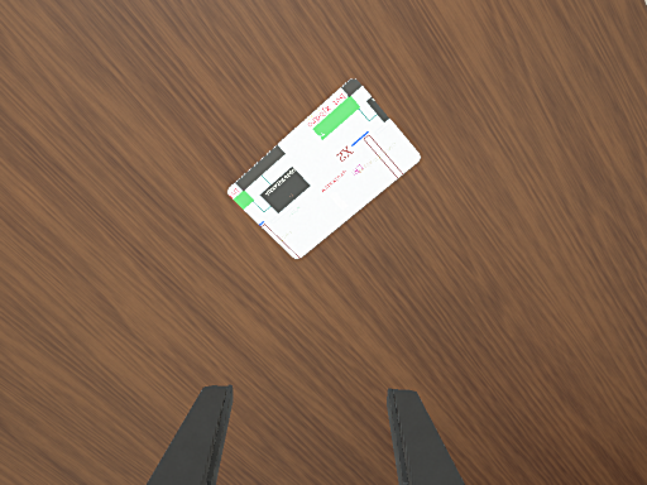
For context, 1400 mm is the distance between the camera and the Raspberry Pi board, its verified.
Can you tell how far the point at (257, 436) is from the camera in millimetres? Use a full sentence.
The distance from the camera to the point at (257, 436) is 363 mm.
